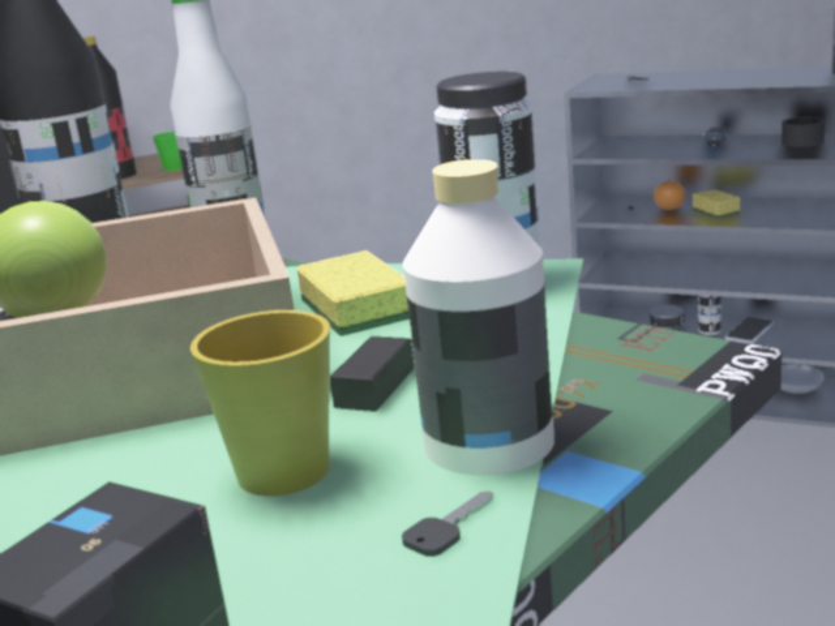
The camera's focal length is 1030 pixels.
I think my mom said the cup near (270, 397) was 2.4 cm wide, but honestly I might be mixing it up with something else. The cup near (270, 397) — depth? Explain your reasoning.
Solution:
True size: about 5.7 cm
Opposite edges: (210, 403), (329, 403)
Size in pixels = 329 - 210 = 119 px
Depth = focal length * true size / size in pixels = 1030 * 5.7 / 119 = 49.3 cm
